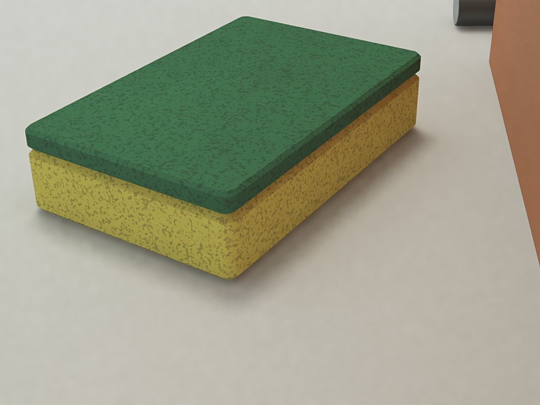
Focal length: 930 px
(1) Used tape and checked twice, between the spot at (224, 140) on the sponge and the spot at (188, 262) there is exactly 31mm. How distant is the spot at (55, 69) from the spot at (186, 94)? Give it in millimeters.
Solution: About 98mm.
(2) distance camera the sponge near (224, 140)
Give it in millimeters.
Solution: About 226mm.
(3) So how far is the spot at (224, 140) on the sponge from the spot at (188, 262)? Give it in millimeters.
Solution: 31mm.
